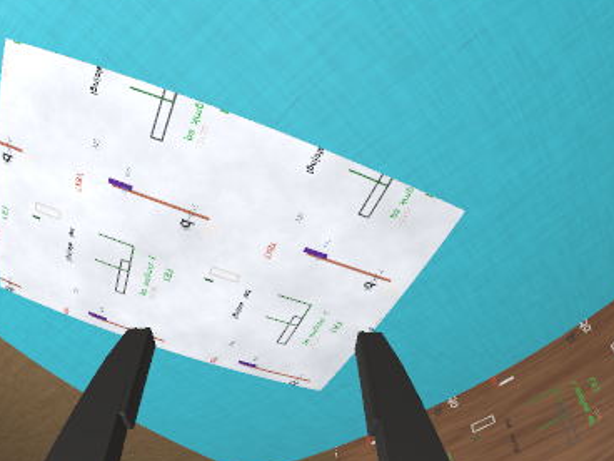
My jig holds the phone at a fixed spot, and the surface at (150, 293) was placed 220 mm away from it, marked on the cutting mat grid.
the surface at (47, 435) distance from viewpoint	1592 mm
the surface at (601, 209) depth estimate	199 mm
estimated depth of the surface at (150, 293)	220 mm
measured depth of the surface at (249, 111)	163 mm
